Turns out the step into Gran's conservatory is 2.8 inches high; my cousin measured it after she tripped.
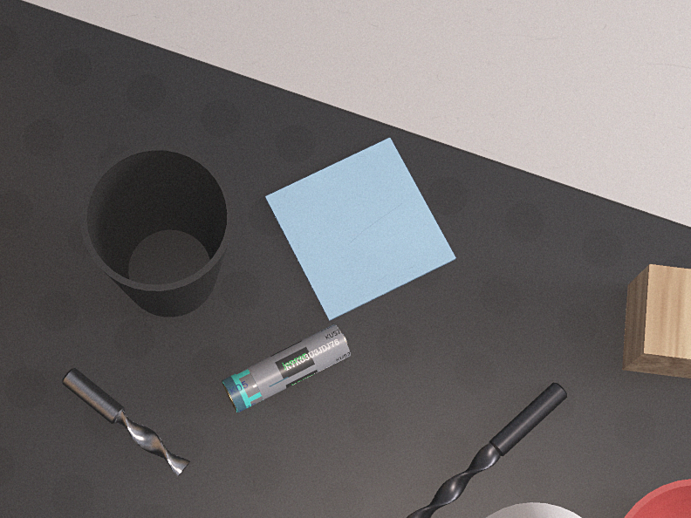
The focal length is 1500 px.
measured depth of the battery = 29.7 inches
